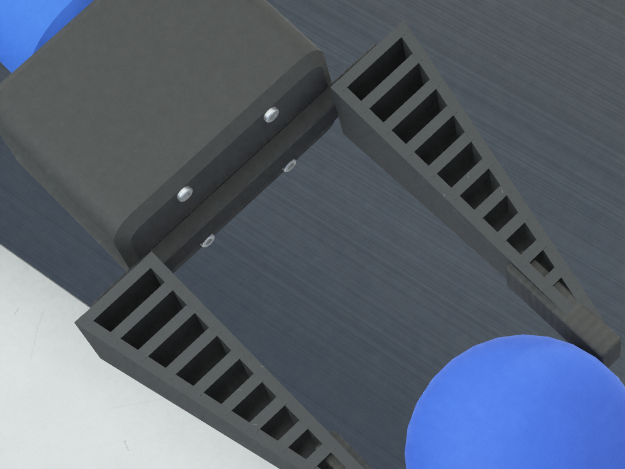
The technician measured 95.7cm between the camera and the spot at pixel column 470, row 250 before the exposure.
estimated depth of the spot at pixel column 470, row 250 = 95.7cm
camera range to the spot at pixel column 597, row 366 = 42.5cm
